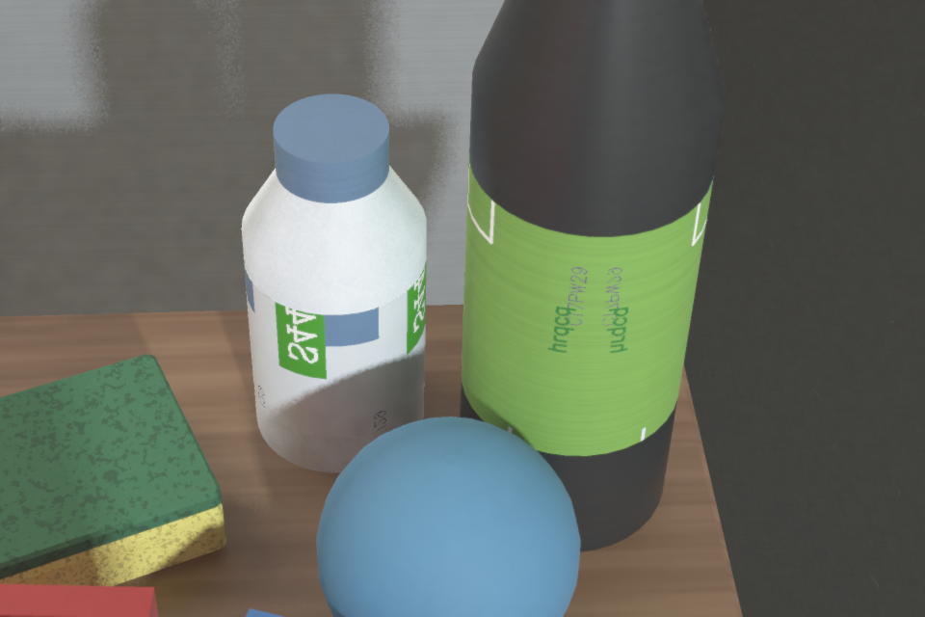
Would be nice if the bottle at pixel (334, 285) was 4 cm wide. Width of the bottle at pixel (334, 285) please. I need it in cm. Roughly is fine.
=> 5 cm
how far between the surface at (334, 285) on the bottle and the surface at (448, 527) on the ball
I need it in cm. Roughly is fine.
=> 8 cm
